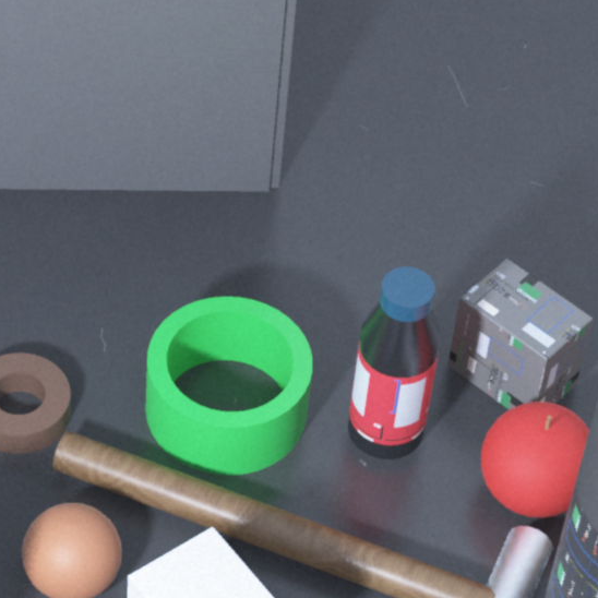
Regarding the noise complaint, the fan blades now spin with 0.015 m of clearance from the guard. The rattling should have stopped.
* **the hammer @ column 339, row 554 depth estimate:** 1.5 m
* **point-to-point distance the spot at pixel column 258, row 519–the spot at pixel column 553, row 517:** 0.2 m
